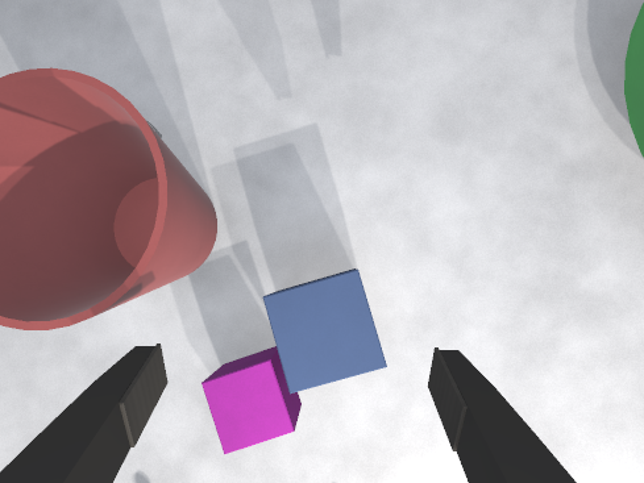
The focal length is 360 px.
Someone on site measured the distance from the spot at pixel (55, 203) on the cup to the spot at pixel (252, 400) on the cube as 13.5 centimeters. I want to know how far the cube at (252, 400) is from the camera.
About 17 centimeters

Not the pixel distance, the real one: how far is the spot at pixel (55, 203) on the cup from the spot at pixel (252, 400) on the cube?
13.5 centimeters

